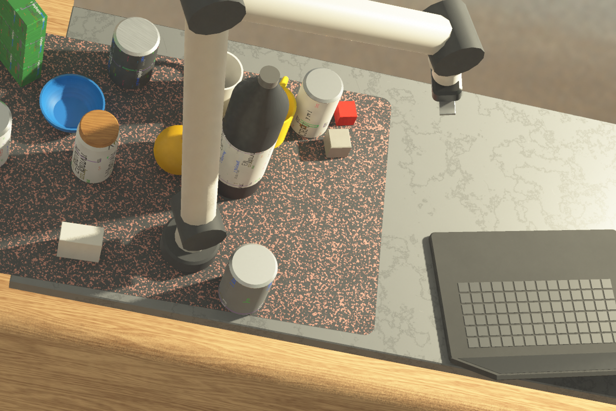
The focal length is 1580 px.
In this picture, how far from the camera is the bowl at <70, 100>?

The bowl at <70, 100> sits about 2.53 metres away.

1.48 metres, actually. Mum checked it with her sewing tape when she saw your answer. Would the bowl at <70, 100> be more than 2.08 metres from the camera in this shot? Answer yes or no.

No.

